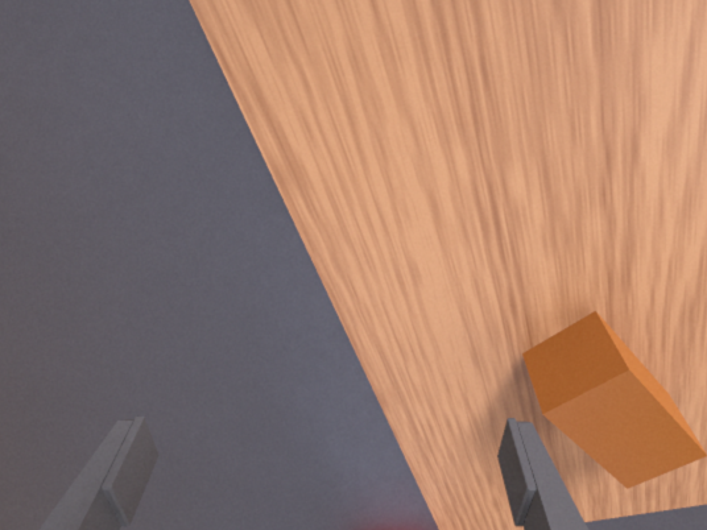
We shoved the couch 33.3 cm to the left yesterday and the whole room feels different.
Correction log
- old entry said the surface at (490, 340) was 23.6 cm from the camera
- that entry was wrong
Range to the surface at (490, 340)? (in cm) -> 23.9 cm
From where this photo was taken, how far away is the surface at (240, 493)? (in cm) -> 32.4 cm
